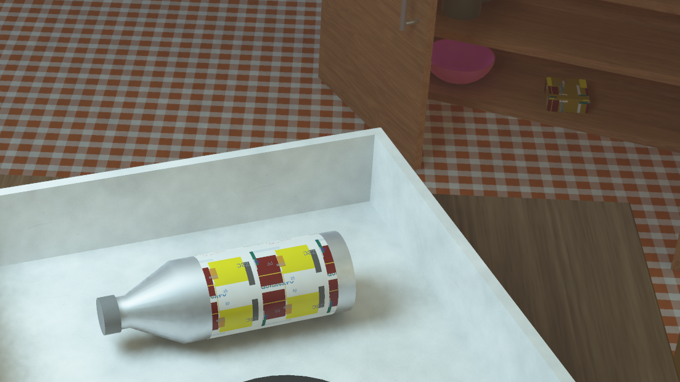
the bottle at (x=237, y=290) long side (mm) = 205
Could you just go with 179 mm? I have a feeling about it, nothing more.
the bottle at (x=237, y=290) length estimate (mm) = 205
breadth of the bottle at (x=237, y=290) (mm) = 66
